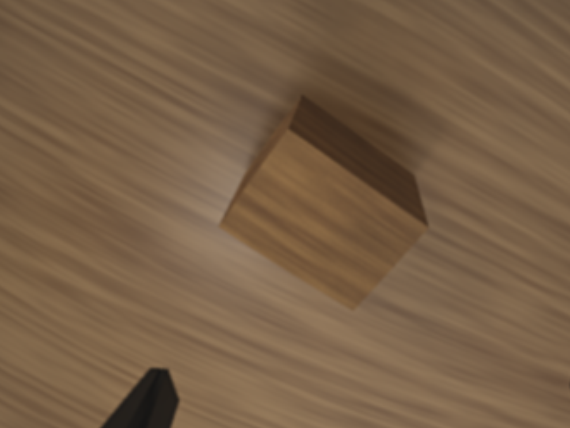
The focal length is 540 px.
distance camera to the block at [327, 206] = 18.8 centimeters.
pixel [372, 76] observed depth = 21.5 centimeters.
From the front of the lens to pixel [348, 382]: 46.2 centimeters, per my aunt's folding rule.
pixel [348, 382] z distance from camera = 46.2 centimeters.
